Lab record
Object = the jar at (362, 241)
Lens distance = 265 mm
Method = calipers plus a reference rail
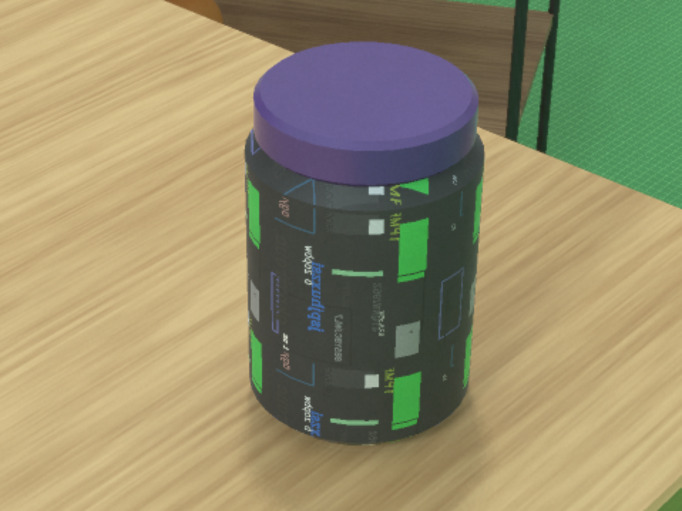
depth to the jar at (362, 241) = 265 mm
